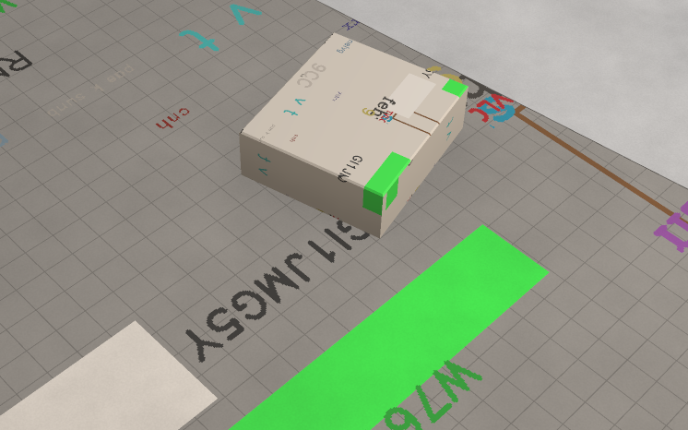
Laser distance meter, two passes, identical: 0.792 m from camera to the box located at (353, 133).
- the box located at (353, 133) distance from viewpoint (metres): 0.792
